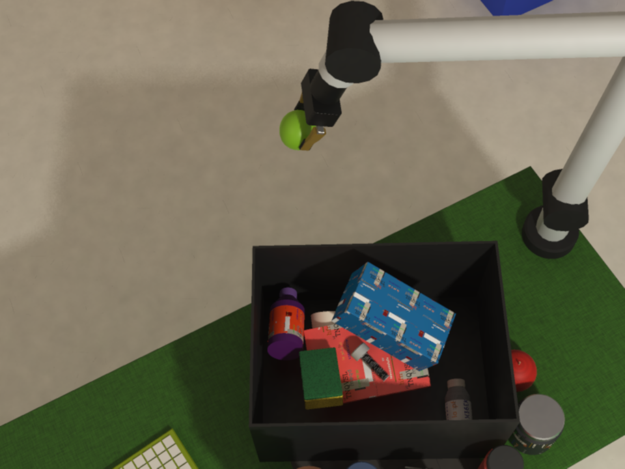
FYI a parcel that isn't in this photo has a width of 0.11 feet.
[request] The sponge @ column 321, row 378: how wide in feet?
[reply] 0.2 feet
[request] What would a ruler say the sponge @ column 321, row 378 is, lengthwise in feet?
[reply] 0.3 feet
